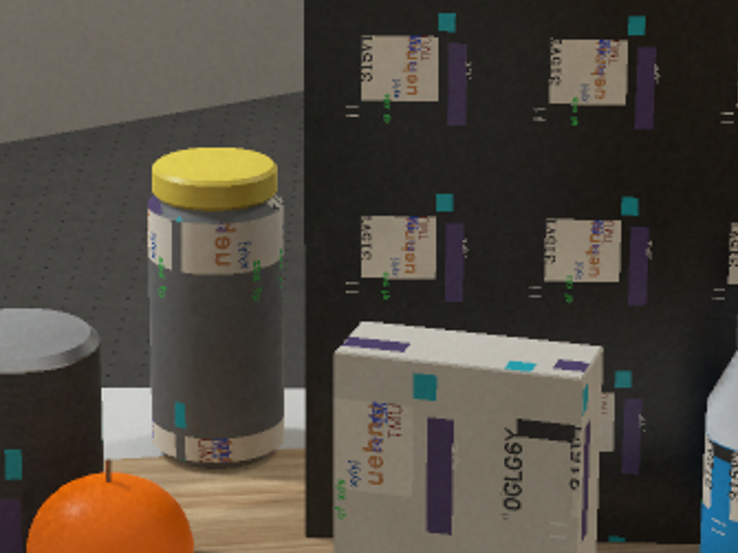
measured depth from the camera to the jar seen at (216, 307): 1.4 m
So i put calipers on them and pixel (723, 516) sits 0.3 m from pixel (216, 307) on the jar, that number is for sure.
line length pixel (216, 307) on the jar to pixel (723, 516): 0.3 m
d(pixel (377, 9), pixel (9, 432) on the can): 0.3 m
